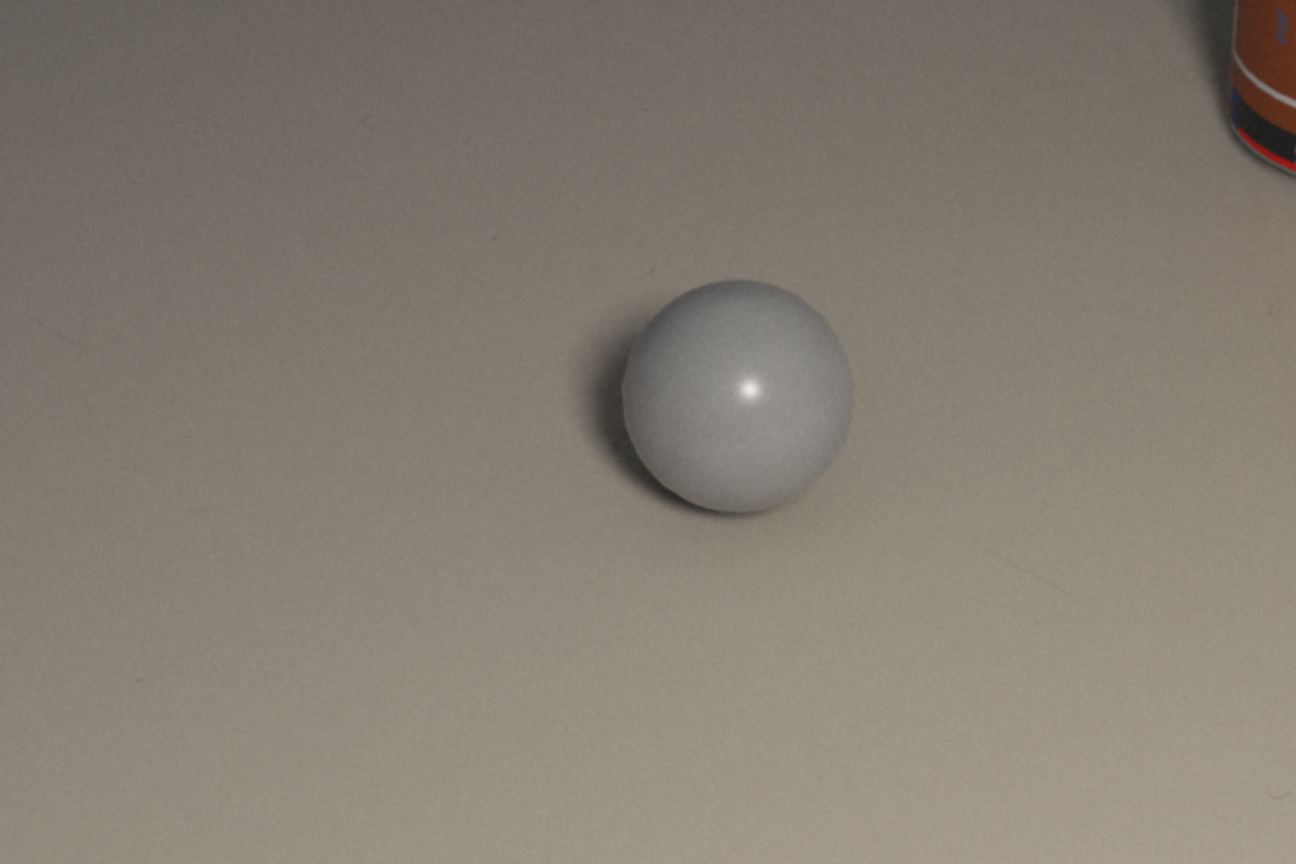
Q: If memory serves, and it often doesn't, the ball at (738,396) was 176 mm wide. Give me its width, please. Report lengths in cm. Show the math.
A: Depth: about 57.0 cm
Endpoints: (623, 396), (853, 396)
Apparent size = 853 - 623 = 230 px
Focal length: about 3140 px
Real size = depth * apparent size / focal length = 57.0 * 230 / 3140 = 4.2 cm
